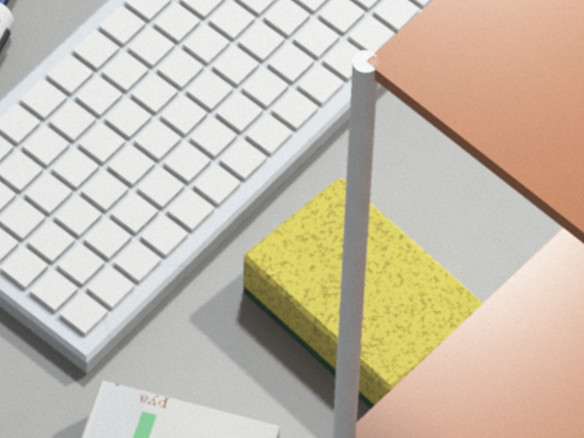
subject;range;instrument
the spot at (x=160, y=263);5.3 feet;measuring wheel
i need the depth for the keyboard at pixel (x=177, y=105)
Depth: 5.4 feet.
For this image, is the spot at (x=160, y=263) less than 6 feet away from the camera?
yes
